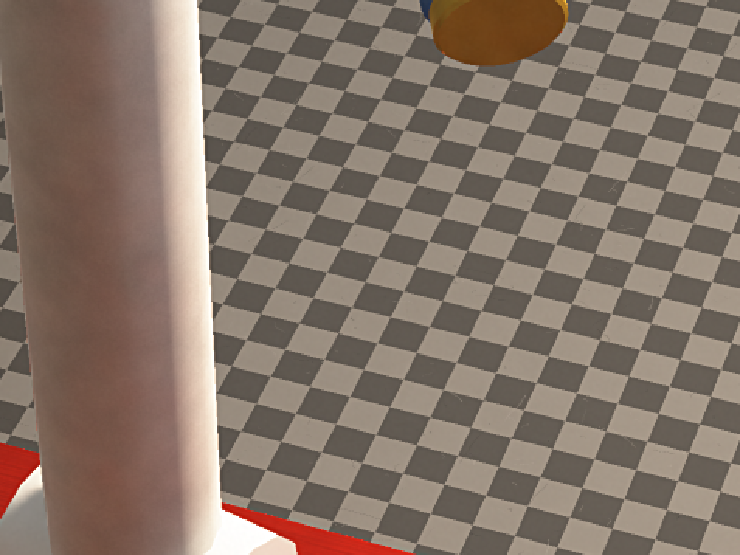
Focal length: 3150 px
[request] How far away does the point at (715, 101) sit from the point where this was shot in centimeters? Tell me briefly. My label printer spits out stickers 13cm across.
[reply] 304cm, roughly.
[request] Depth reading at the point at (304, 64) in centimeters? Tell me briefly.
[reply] 307cm from the camera.
